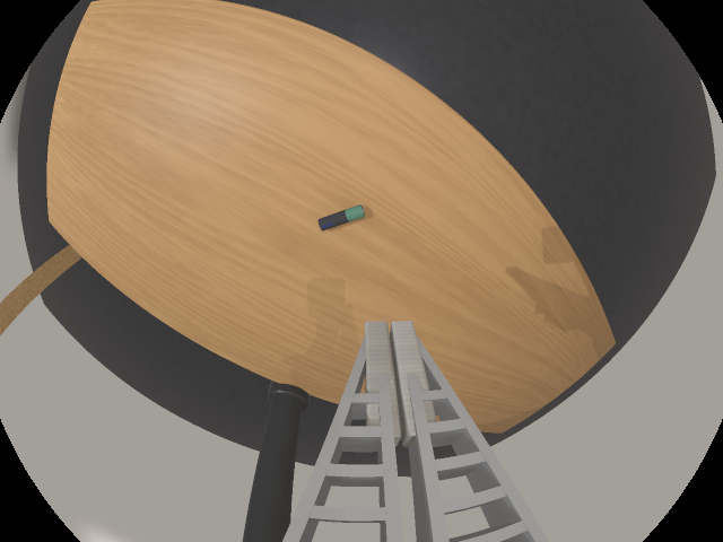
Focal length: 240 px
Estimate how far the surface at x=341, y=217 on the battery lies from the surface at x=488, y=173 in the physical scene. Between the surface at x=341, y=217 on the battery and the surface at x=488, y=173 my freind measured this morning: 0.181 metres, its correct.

It comes to 0.181 metres.

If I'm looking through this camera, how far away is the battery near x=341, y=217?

The camera is 0.259 metres from the battery near x=341, y=217.

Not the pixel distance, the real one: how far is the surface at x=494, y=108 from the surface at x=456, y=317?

I get 1.139 metres.

